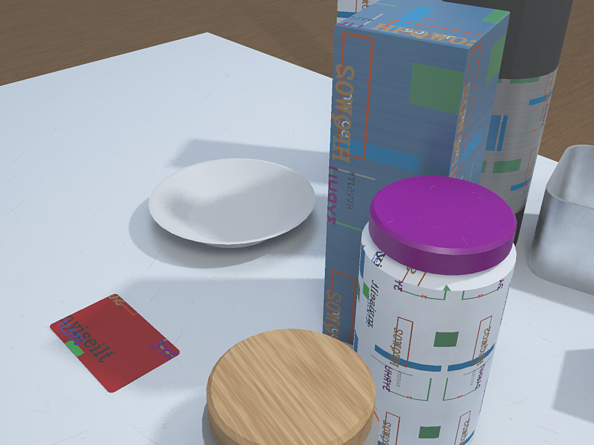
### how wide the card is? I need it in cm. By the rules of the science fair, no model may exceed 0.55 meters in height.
5.5 cm

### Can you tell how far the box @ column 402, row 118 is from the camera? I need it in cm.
35.3 cm

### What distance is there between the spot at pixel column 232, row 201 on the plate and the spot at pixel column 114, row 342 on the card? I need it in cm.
19.3 cm

